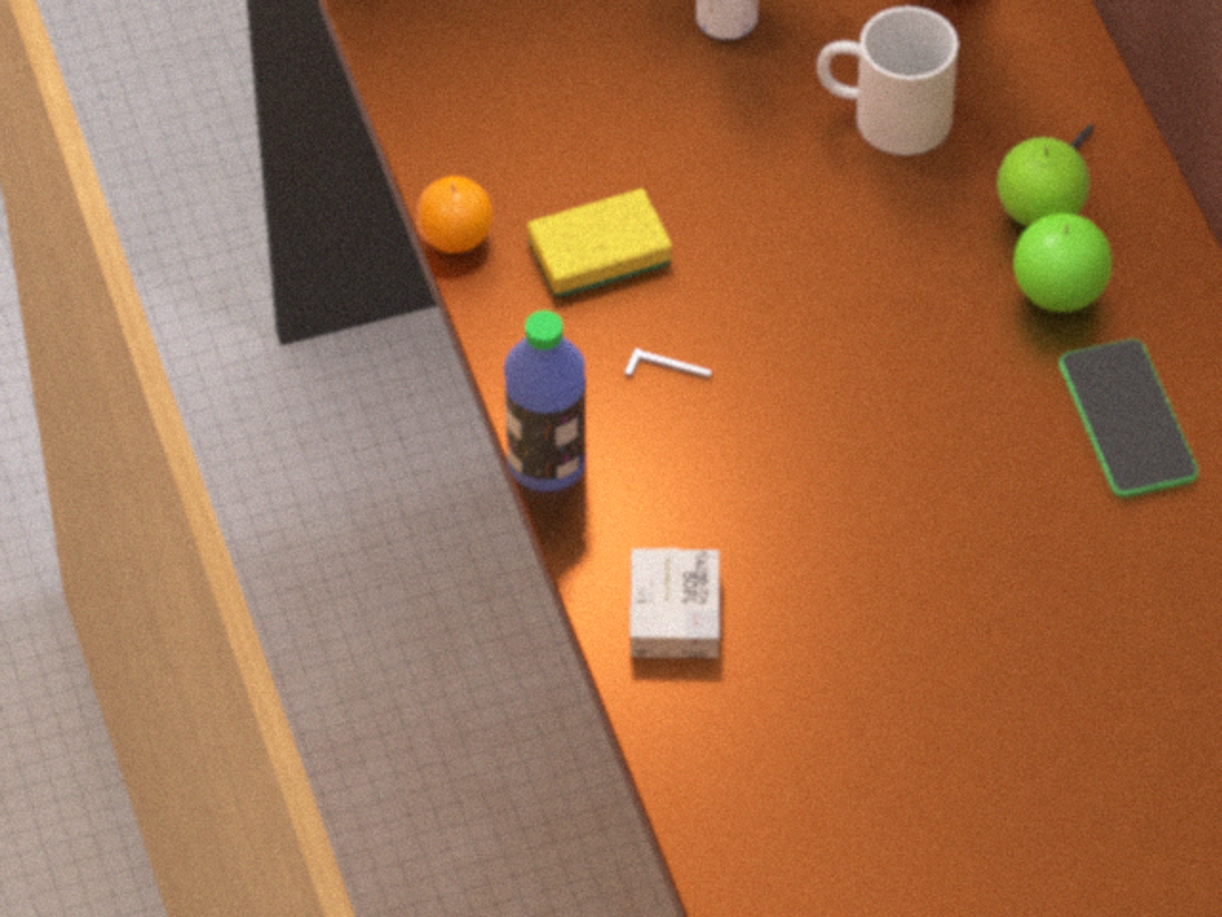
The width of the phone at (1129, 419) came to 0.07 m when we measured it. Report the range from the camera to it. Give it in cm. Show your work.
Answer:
True size ≈ 7.0 cm (your figure)
Endpoints: (1088, 435), (1167, 401)
Apparent size = √((1167 - 1088)² + (435 - 401)²) = 86 px
Focal length ≈ 5110 px
Distance from the camera = focal length · true size / apparent size = 5110 · 7.0 / 86 = 415.9 cm
